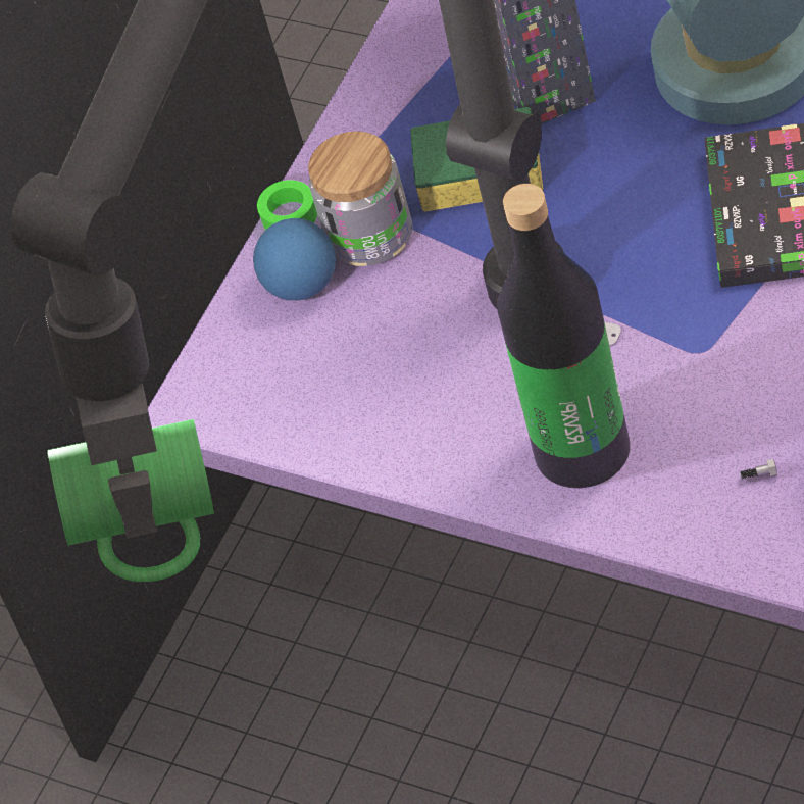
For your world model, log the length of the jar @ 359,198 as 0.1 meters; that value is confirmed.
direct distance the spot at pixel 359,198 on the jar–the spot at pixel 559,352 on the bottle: 0.3 meters.
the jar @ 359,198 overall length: 0.1 meters.
